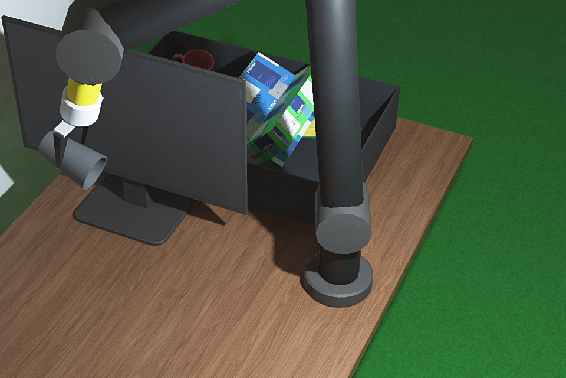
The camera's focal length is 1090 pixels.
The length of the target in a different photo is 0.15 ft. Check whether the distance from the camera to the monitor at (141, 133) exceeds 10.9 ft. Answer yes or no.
No
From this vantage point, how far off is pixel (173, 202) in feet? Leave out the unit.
7.8
